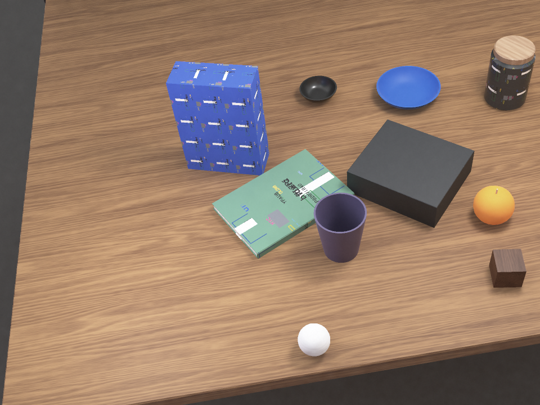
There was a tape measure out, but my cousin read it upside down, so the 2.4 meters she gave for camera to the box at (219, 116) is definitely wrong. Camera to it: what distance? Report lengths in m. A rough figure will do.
About 1.3 meters.
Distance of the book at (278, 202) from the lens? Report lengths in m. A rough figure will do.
It's 1.3 meters away.
